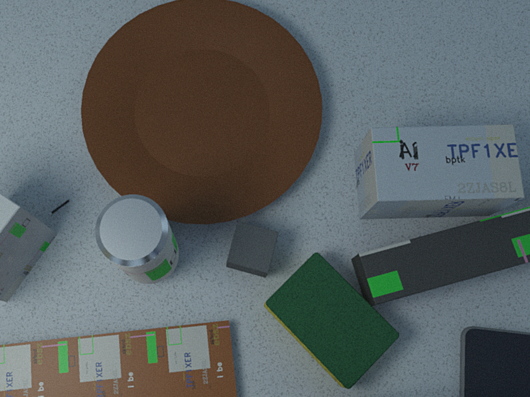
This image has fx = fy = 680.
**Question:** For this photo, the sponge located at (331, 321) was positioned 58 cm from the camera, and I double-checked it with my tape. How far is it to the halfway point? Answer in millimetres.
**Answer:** 290

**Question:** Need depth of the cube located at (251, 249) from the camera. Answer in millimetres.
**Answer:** 591

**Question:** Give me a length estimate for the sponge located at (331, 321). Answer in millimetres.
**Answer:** 99

